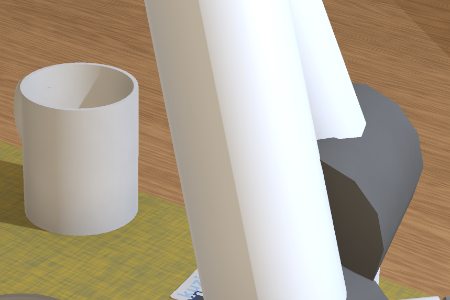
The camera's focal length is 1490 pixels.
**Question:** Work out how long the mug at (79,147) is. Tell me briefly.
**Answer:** 12 cm.

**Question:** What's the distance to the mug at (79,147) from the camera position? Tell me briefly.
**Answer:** Estimated at 97.2 cm.

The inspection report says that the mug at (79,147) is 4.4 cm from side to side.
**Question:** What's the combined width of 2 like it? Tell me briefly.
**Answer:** That would be 8.8 cm.

